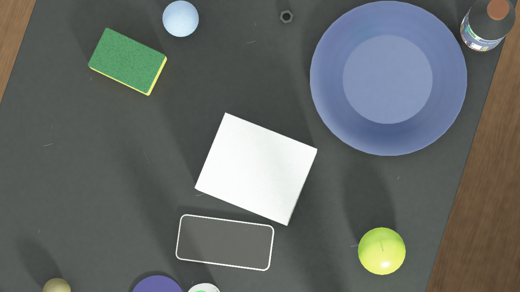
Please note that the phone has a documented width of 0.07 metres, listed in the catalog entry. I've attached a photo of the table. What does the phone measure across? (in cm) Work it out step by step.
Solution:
Physical size = 7.0 cm (as stated)
There's nothing to calculate: the width is 7.0 cm.
